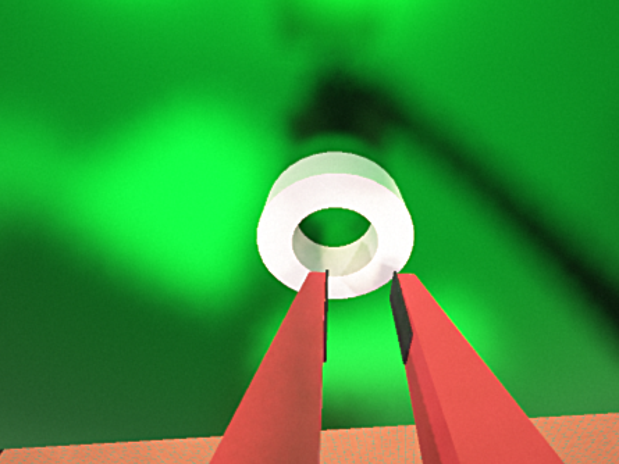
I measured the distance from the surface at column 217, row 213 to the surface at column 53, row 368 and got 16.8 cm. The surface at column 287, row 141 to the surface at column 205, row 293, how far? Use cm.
Straight line: 9.1cm.
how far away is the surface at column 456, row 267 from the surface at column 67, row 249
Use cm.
I get 17.8cm.
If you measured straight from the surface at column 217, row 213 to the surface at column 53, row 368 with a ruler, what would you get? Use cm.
I get 16.8cm.
